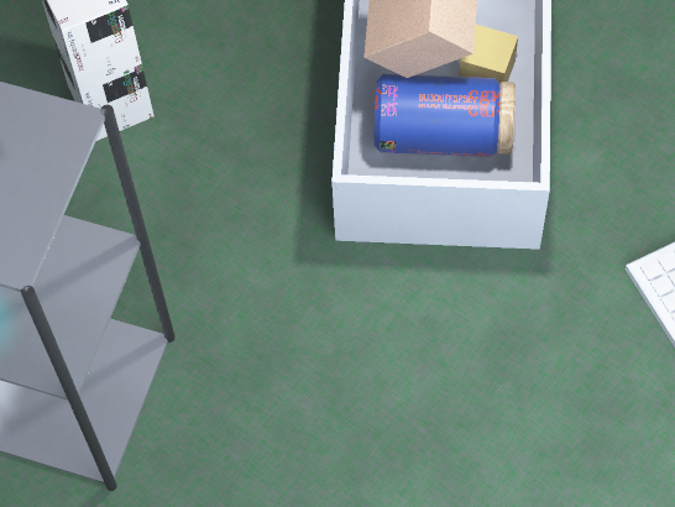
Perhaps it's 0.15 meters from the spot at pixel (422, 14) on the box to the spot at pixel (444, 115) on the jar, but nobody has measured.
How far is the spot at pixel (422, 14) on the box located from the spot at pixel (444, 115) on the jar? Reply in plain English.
Straight-line distance, the spot at pixel (422, 14) on the box to the spot at pixel (444, 115) on the jar: 0.11 meters.

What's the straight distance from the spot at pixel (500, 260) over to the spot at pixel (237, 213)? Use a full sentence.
The distance from the spot at pixel (500, 260) to the spot at pixel (237, 213) is 0.26 meters.

